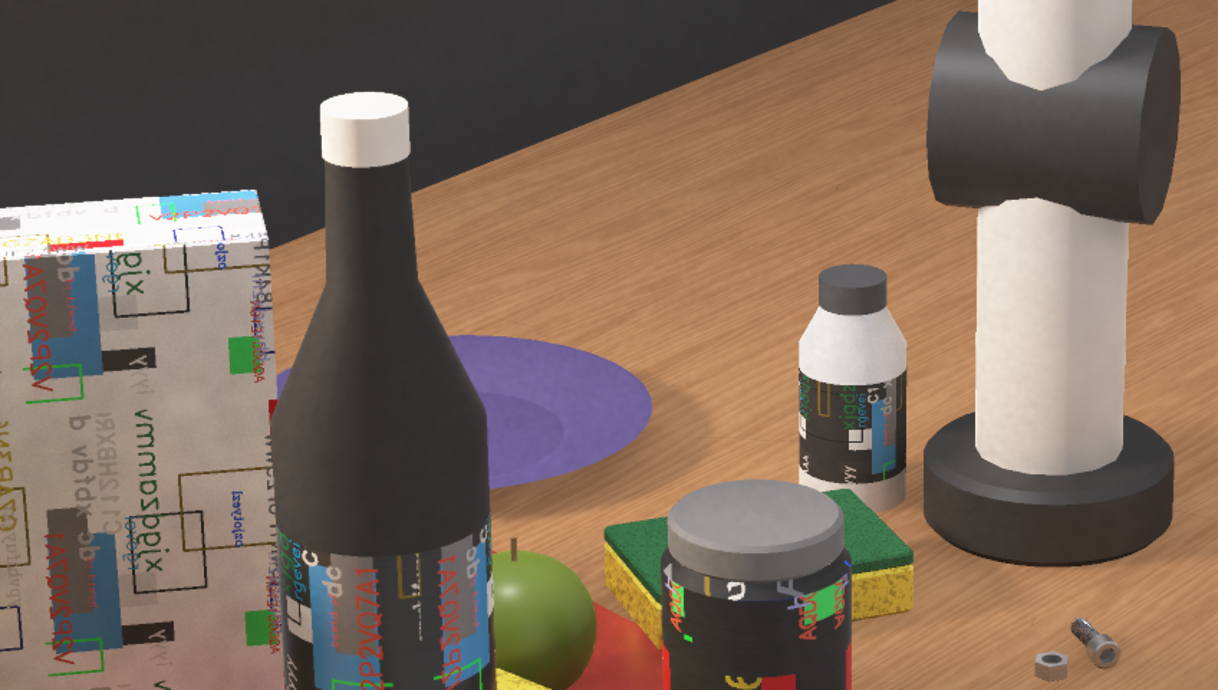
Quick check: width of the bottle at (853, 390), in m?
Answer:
0.05 m
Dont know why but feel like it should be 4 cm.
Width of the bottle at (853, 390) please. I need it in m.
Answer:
0.05 m
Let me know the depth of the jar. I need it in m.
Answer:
1.49 m
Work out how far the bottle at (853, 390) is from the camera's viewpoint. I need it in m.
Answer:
1.76 m
